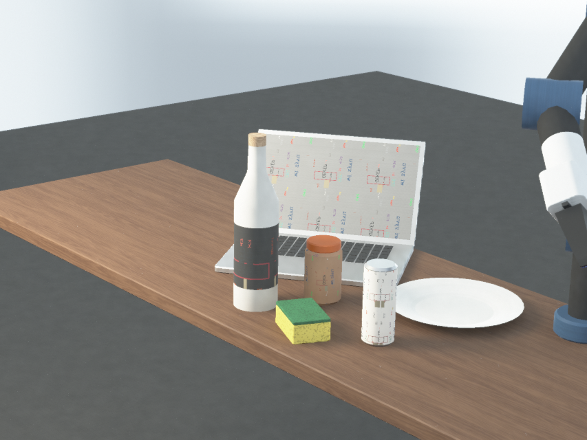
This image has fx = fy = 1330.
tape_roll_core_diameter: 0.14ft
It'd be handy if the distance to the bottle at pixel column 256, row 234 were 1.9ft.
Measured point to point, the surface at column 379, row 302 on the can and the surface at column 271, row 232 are 0.8ft apart.
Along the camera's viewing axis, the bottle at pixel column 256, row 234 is 7.3ft out.
